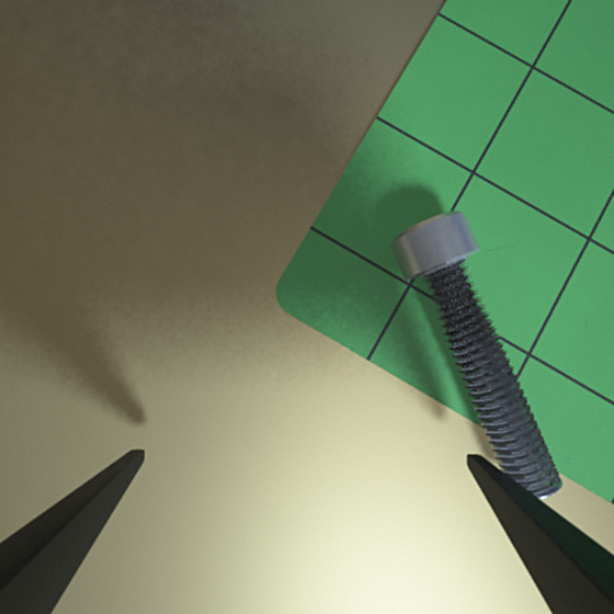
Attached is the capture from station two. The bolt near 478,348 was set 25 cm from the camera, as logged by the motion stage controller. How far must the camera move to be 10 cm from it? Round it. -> 15 cm
